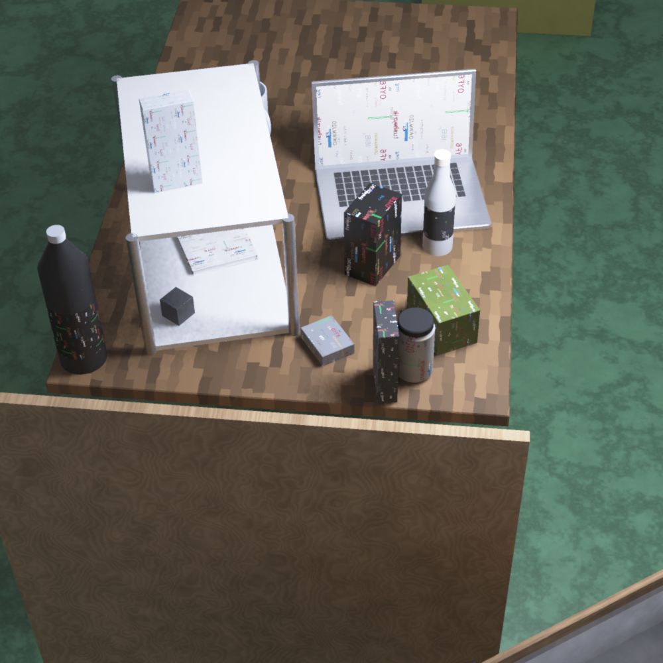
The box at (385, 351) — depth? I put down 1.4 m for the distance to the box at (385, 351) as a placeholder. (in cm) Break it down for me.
Actual size ≈ 4.4 cm
Endpoints: (373, 352), (398, 352)
Size in pixels = 398 − 373 = 25 px
Focal length ≈ 1310 px
Distance = focal length × actual size ÷ size in pixels = 1310 × 4.4 ÷ 25 = 230.6 cm
